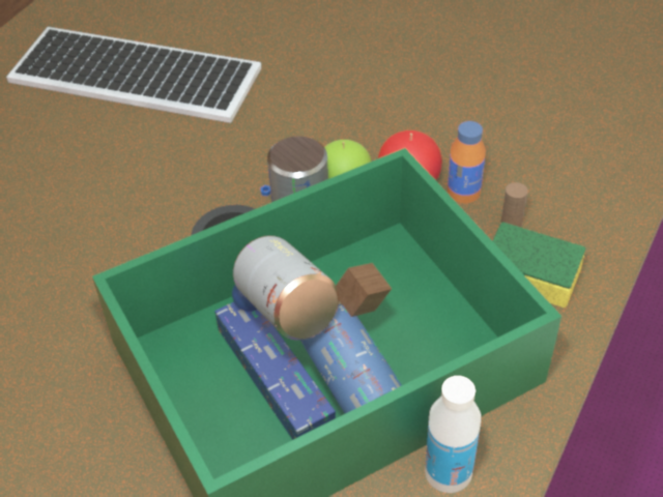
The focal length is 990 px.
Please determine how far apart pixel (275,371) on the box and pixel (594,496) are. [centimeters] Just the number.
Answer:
106.4
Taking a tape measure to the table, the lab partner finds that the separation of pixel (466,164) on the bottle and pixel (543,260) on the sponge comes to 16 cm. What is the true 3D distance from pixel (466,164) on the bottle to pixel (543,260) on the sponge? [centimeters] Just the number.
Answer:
16
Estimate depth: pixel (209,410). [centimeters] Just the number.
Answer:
107.1
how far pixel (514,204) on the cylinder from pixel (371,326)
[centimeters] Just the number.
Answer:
23.6
